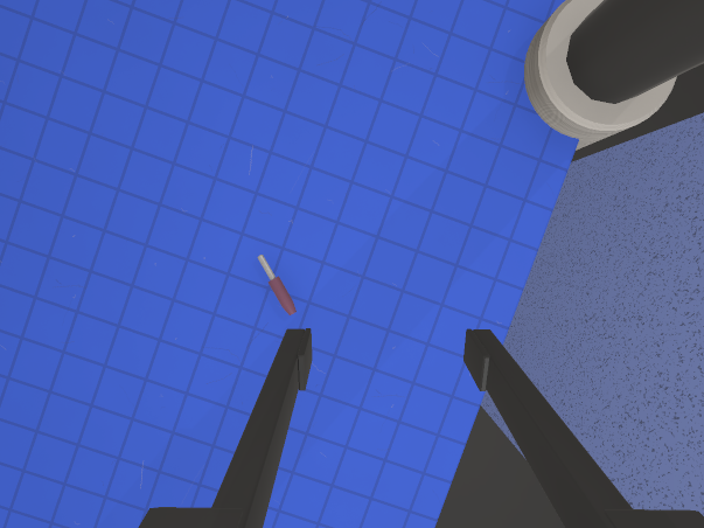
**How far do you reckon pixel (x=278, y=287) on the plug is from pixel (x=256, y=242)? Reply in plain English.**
Looks like 35 millimetres.

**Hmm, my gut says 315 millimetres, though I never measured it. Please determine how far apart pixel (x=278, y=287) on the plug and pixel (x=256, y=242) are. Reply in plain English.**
About 35 millimetres, straight-line.

